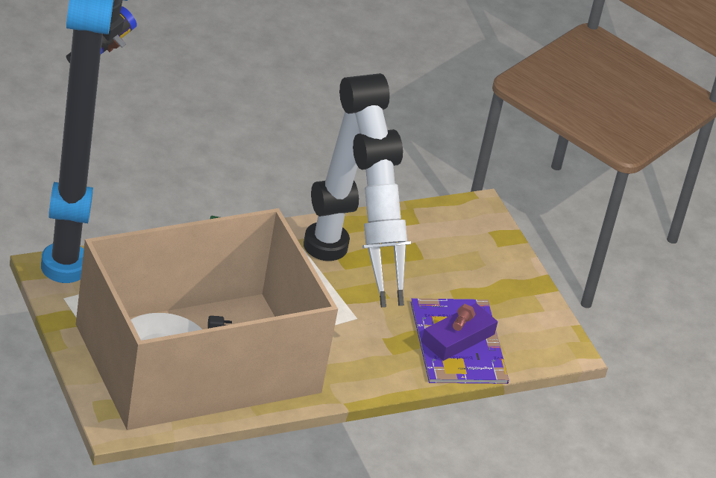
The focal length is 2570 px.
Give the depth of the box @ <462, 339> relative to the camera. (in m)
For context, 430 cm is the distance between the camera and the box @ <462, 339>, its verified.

4.3

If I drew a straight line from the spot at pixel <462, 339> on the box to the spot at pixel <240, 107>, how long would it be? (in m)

1.56

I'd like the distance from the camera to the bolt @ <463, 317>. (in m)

4.31

